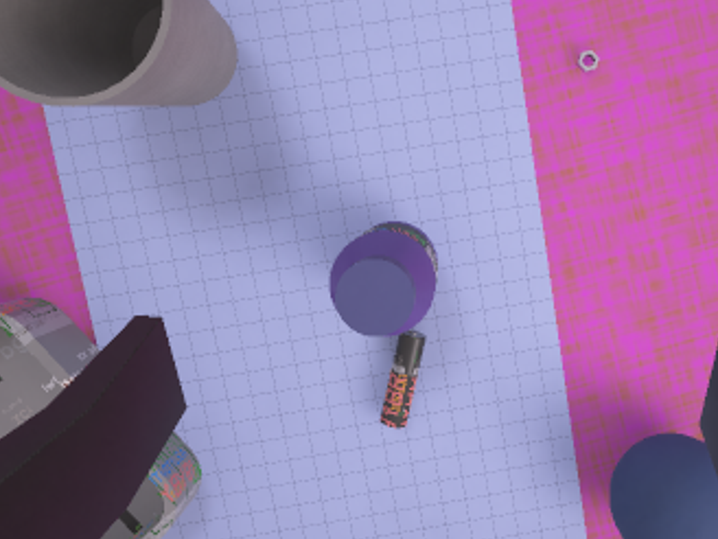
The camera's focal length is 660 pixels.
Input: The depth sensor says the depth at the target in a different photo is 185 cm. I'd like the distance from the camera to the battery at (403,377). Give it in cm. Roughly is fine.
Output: 35
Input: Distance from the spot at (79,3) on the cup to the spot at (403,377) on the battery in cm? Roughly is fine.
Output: 23
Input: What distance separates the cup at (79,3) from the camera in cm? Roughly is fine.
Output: 31
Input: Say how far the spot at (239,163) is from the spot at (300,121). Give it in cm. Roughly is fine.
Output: 4
